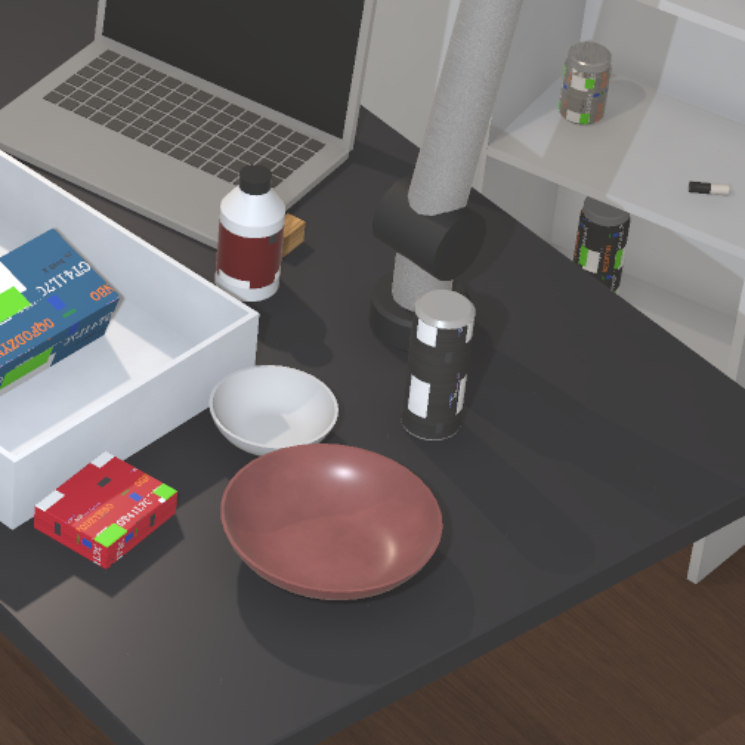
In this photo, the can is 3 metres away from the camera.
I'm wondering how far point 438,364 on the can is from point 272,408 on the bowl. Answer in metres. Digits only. 0.17
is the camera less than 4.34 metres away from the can Yes
